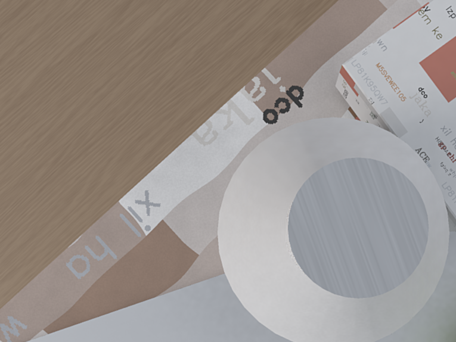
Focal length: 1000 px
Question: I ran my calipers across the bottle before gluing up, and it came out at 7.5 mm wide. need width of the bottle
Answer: 7.5 mm can't be right. It looks like about 7.5 cm.

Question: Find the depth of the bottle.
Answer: 21.3 cm.

